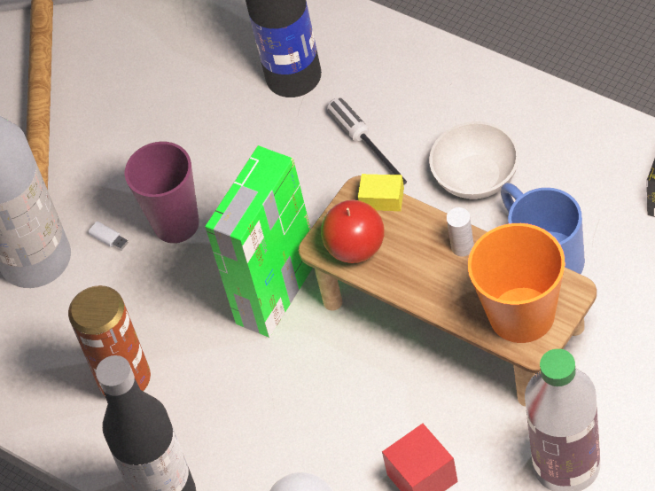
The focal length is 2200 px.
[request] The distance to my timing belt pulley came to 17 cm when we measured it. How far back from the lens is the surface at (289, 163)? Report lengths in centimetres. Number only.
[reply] 204
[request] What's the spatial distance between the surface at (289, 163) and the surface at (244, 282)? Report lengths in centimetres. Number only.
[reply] 12
